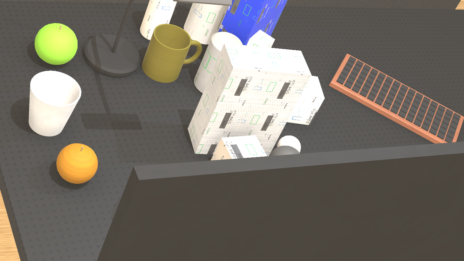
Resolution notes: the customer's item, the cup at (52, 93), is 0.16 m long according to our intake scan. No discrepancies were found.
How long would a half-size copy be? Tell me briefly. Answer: That would be 0.08 m.
